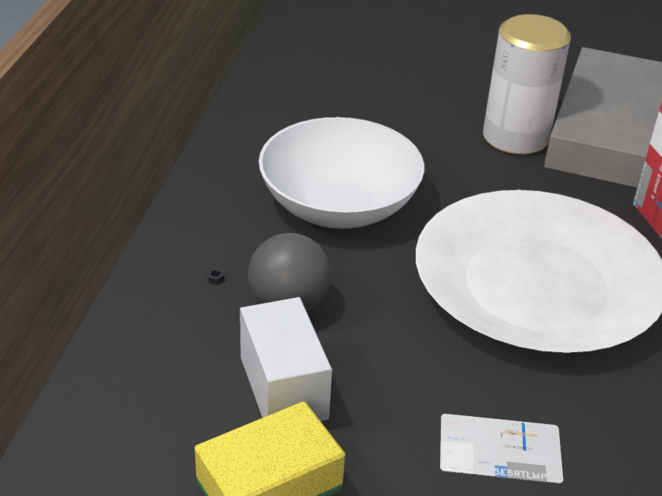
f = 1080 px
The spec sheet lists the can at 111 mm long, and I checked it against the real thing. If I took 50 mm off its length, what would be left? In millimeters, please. 61 mm
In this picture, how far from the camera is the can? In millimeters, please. 837 mm
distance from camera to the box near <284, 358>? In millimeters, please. 638 mm
